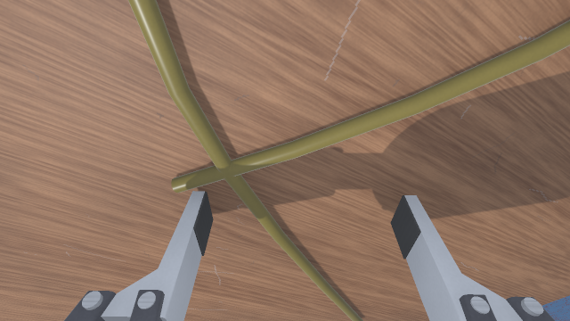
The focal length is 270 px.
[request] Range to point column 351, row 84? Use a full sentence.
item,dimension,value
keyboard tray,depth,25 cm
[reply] Point column 351, row 84 sits 8.5 cm from the camera.
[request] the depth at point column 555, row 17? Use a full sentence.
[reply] The distance from the camera to point column 555, row 17 is 7.4 cm.
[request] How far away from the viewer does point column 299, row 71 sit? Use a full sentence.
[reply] Point column 299, row 71 has a depth from the camera of 8.2 cm.
